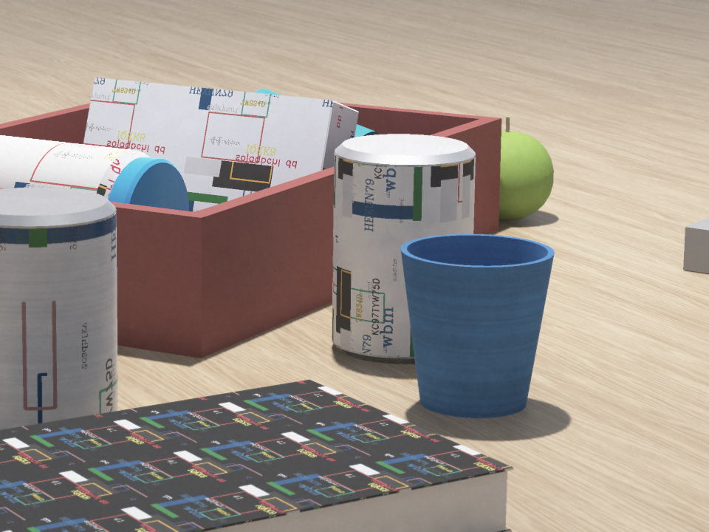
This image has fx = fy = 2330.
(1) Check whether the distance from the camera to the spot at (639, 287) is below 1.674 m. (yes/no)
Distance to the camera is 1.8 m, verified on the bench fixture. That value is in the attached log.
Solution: No
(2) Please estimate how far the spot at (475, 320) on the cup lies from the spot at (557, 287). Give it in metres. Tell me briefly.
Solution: 0.382 m
